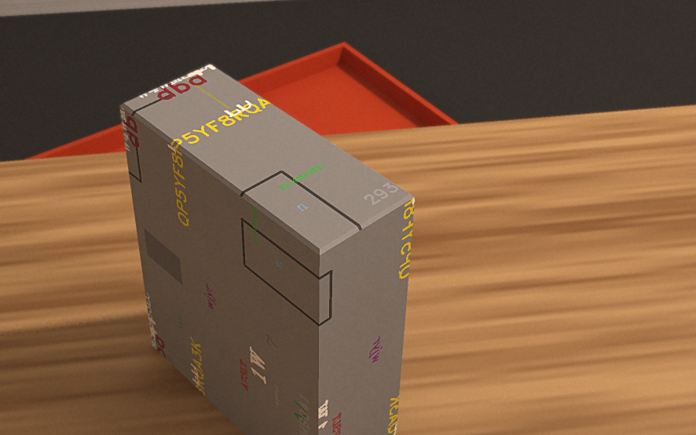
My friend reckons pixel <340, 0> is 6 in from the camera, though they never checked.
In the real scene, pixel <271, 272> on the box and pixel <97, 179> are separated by 6 in, point to point.
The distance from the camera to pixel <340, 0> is 38 in.
